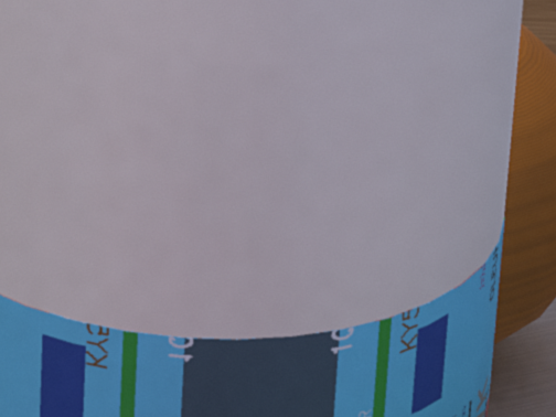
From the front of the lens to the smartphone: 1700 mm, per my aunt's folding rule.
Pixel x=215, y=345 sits 503 mm from the camera.
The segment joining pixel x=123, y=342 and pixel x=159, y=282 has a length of 9 mm.
